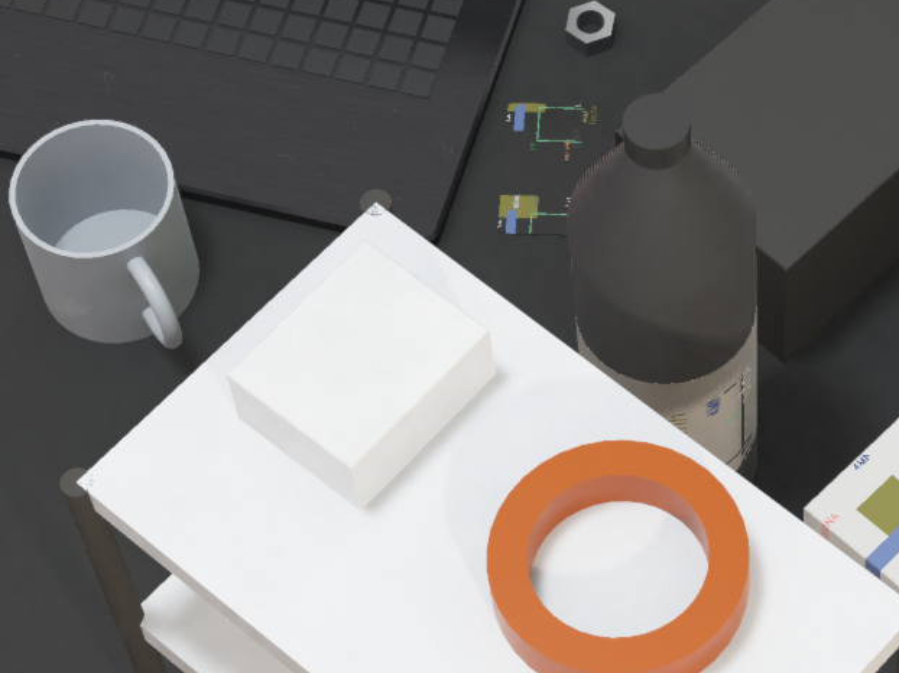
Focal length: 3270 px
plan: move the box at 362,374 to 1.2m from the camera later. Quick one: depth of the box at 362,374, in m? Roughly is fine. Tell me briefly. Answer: The distance from the camera to the box at 362,374 is 1.4m.
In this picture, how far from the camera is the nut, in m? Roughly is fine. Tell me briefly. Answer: The range from the camera to the nut is 1.8m.
